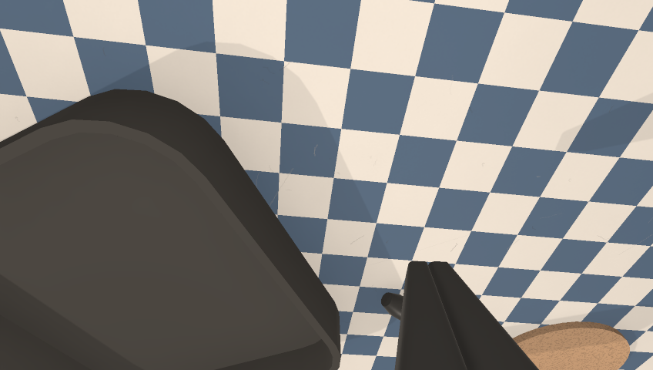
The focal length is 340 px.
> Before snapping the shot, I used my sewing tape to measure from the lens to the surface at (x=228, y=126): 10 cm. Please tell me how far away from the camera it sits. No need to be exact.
10 cm
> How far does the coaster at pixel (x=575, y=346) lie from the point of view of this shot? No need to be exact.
~16 cm
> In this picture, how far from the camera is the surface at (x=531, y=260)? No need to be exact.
~13 cm
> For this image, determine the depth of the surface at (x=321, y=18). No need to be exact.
~8 cm
